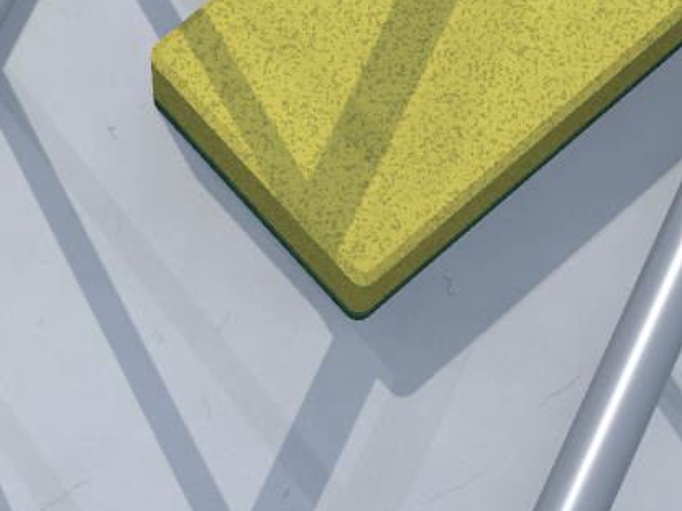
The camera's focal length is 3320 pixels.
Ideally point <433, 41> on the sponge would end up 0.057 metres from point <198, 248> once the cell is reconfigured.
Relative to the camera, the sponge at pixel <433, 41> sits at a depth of 0.679 metres.
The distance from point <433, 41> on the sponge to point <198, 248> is 0.068 metres.
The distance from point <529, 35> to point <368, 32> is 0.033 metres.
